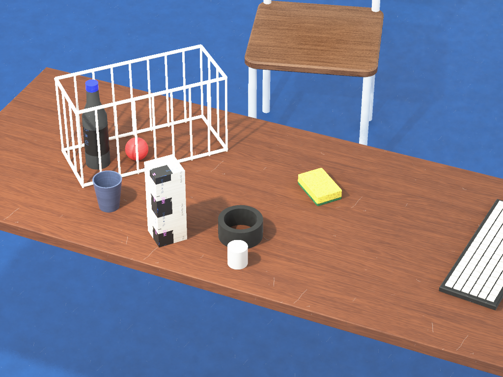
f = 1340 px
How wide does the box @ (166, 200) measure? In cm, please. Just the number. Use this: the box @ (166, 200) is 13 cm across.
13
